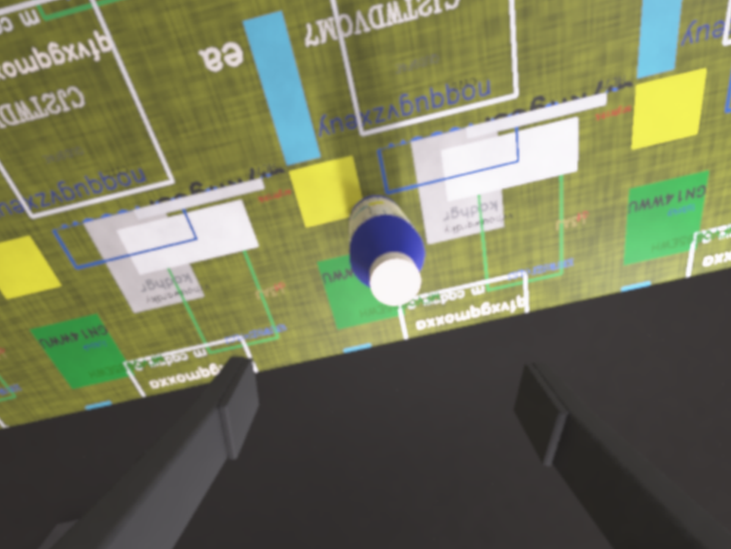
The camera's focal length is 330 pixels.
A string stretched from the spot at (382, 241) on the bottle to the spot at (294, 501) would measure 74.4 in.
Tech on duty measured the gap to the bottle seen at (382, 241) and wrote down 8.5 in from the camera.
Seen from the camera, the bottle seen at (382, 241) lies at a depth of 8.5 in.
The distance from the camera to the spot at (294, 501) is 65.1 in.
